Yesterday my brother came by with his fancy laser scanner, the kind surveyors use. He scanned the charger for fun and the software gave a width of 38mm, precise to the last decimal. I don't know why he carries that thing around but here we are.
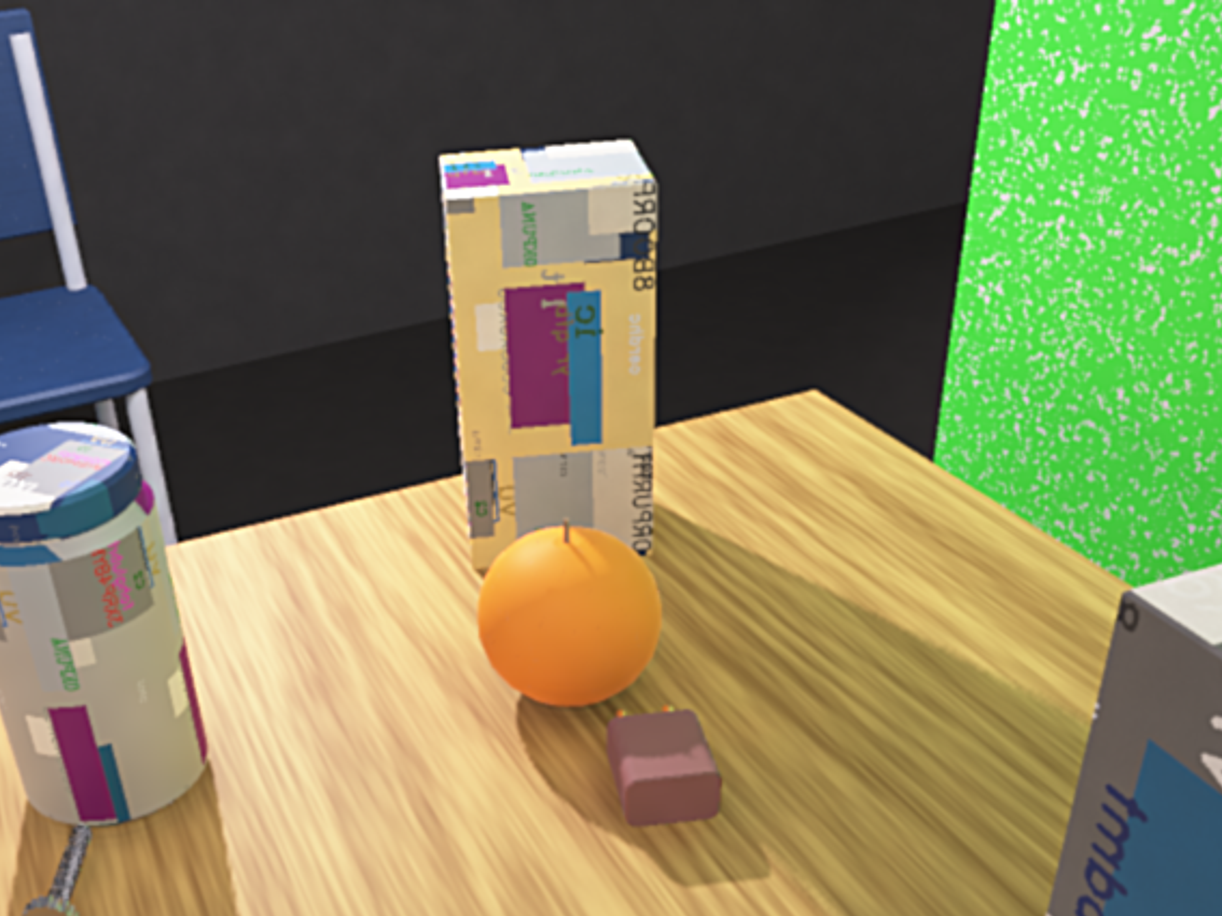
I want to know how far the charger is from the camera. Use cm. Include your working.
Actual size: about 3.8 cm (from the question)
Edges: (612, 770), (712, 759)
Size in the image = sqrt((712 - 612)^2 + (770 - 759)^2) = 101 px
Focal length: about 1380 px
Depth = focal length * actual size / size in the image = 1380 * 3.8 / 101 = 51.9 cm
